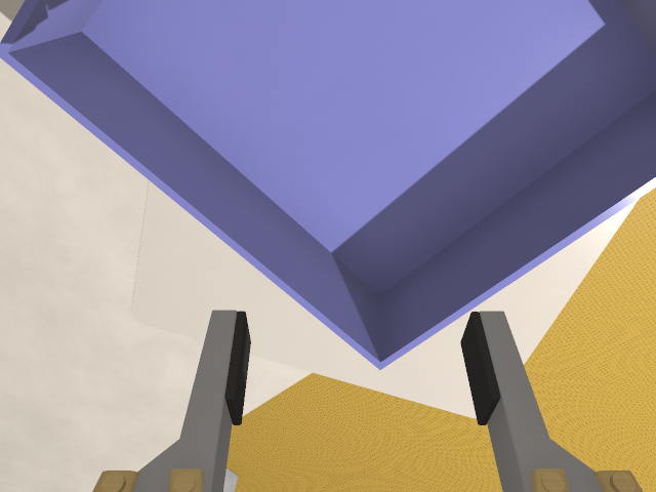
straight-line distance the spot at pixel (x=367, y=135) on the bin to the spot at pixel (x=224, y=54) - 108 millimetres
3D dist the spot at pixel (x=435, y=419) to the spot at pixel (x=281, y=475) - 567 millimetres
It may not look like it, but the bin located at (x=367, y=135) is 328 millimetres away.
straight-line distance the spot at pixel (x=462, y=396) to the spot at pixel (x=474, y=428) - 1094 millimetres
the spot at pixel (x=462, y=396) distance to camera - 438 millimetres
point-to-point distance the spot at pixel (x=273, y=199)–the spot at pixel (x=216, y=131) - 58 millimetres
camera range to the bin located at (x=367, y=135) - 328 millimetres
